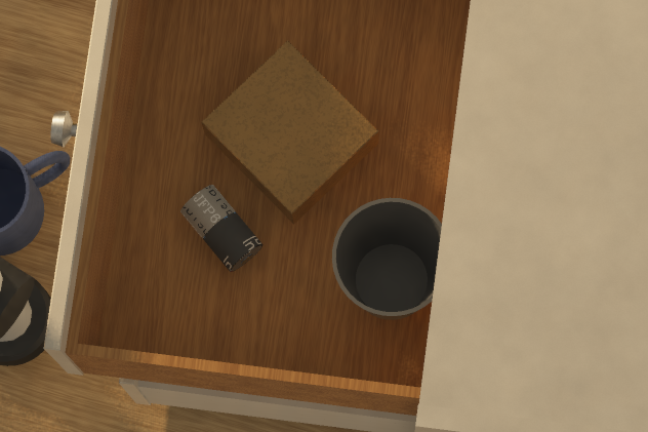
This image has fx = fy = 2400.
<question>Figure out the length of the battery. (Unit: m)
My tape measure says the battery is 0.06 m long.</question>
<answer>0.06 m</answer>
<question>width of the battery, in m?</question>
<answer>Approximately 0.03 m</answer>
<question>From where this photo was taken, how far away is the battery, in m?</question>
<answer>Approximately 1.7 m</answer>
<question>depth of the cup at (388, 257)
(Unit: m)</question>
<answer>Approximately 1.72 m</answer>
